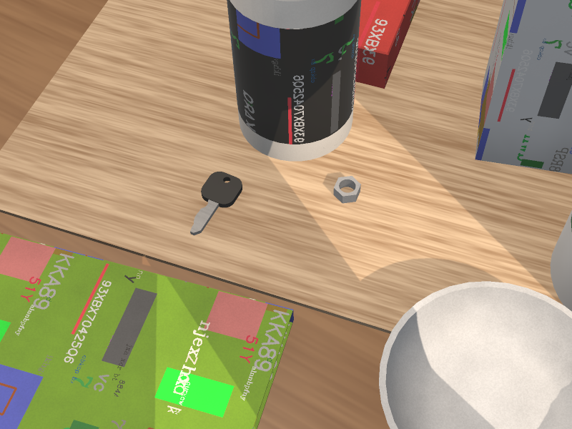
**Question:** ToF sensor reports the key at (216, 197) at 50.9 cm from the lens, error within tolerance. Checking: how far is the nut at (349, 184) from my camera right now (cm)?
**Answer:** Seen from the camera, the nut at (349, 184) lies at a depth of 51.4 cm.

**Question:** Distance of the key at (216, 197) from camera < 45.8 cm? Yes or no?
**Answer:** No.

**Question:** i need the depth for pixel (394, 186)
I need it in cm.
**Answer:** Along the camera's viewing axis, pixel (394, 186) is 51.6 cm out.

